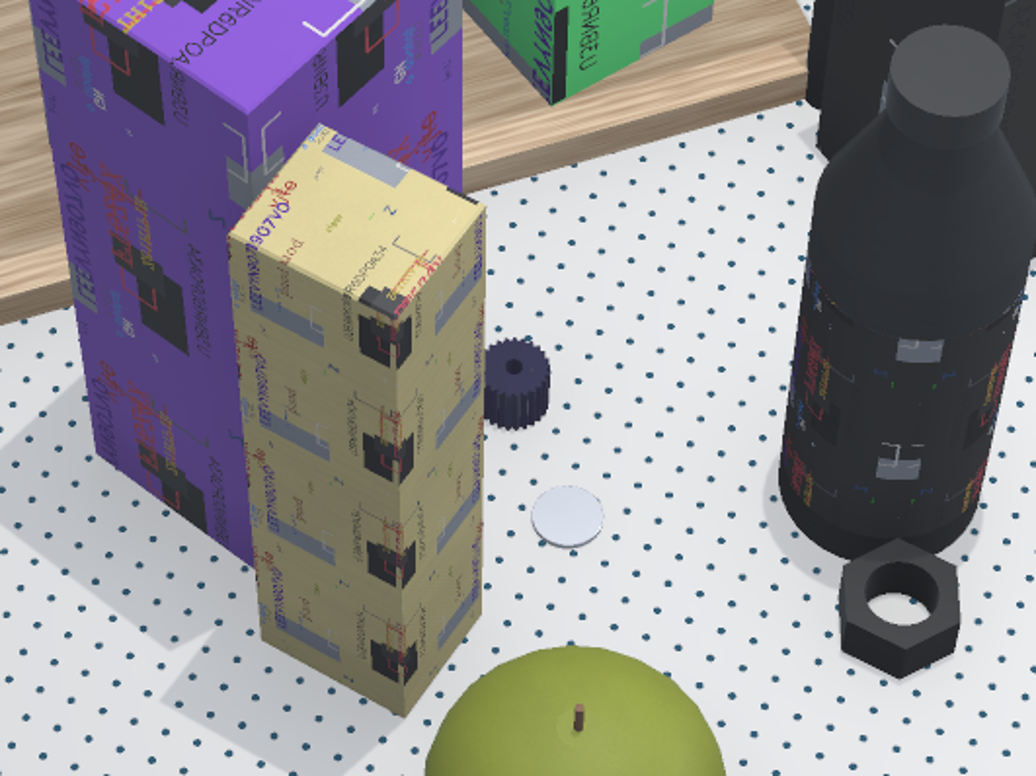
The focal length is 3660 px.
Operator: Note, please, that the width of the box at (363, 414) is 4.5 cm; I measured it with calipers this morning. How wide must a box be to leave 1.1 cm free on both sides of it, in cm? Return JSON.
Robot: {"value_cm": 6.7}
